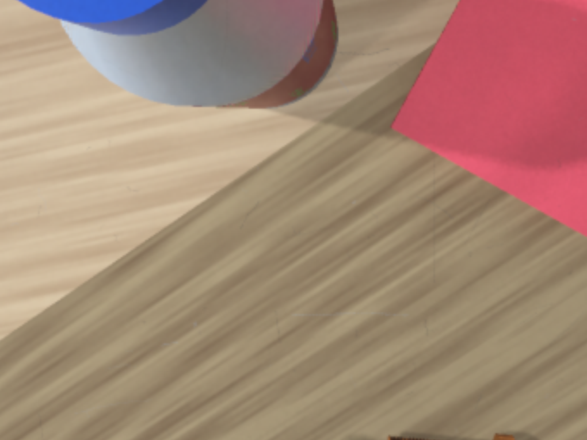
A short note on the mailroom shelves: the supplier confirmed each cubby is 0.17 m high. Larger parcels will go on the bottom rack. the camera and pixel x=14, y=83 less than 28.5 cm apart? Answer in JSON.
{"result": true}

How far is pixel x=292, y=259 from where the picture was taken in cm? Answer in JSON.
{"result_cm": 22.9}

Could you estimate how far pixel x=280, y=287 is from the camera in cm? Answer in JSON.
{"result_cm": 23.1}

